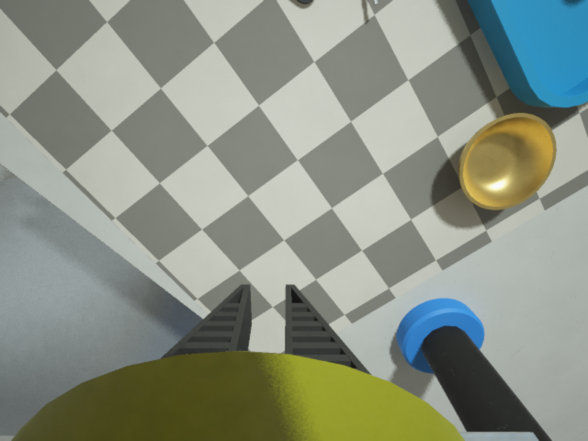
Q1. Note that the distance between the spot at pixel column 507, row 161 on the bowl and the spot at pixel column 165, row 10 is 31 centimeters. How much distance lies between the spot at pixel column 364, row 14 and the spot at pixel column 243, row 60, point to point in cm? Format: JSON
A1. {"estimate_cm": 9.9}

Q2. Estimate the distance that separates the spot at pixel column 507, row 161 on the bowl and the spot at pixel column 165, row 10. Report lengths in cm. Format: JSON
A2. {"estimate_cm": 31}

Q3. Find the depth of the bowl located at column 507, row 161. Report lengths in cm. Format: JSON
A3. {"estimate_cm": 27.8}

